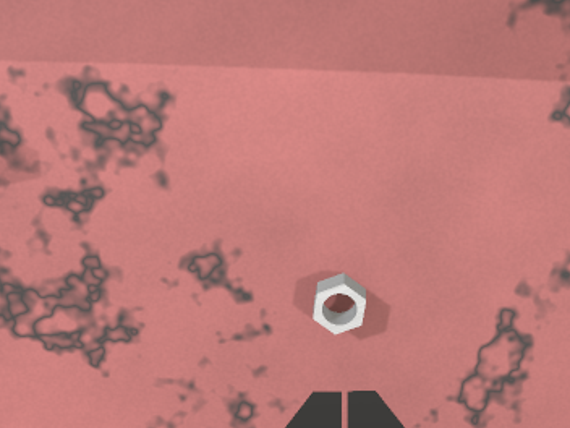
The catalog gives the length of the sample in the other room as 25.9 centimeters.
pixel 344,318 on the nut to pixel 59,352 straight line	5.8 centimeters.
